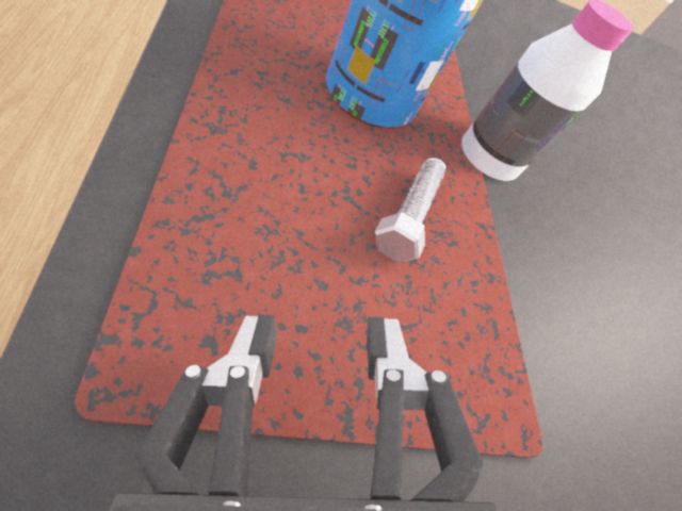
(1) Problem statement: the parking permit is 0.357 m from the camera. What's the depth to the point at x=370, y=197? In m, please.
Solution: Approx. 0.259 m.
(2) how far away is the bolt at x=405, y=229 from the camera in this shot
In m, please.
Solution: Approx. 0.219 m.
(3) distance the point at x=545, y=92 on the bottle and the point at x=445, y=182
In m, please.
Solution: Approx. 0.081 m.
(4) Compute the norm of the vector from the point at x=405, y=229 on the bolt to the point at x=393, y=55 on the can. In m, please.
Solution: Approx. 0.112 m.
